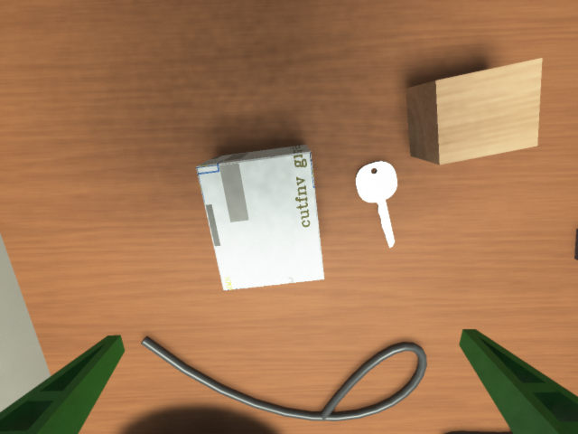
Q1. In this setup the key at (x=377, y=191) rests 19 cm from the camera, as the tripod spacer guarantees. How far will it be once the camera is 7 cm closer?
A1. 12 cm.

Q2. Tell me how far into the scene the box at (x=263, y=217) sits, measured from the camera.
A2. Roughly 15.4 cm.

